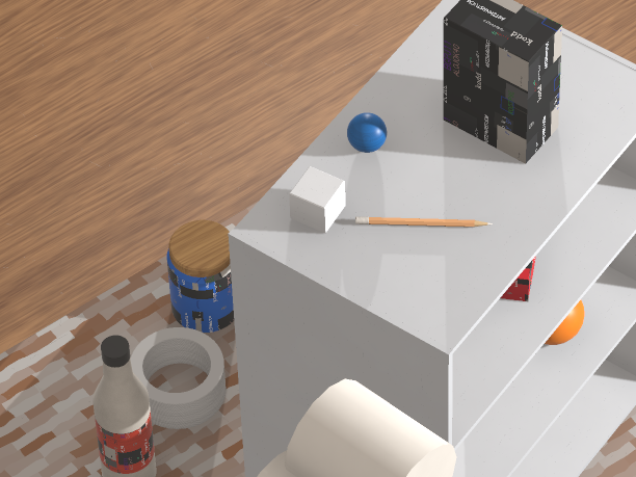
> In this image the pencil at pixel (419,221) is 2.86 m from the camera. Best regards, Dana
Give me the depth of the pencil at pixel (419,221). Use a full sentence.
The camera is separated from the pencil at pixel (419,221) by 2.86 m.
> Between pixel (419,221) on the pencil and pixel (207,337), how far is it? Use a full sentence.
From pixel (419,221) on the pencil to pixel (207,337) it is 0.45 m.
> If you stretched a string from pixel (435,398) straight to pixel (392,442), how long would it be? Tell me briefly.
Pixel (435,398) and pixel (392,442) are 0.13 m apart.
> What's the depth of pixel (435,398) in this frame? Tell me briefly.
In camera coordinates, pixel (435,398) has a depth of 2.84 m.
